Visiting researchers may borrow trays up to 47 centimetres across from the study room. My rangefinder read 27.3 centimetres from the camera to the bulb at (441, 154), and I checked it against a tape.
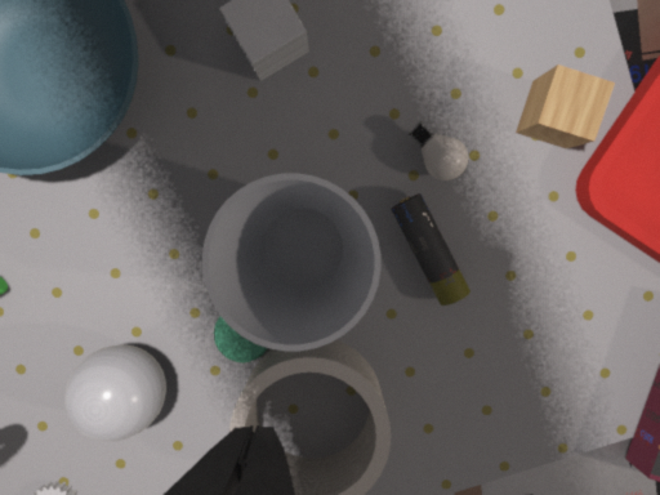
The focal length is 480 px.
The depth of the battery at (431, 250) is 28.1 centimetres.
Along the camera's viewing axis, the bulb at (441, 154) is 27.3 centimetres out.
